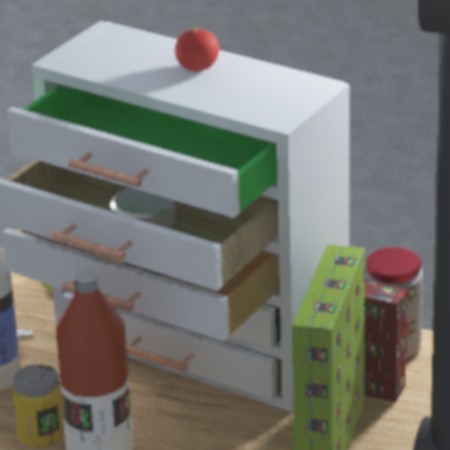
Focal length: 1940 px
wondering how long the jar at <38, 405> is 0.11 m.
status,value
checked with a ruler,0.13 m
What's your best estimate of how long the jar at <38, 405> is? 0.13 m.
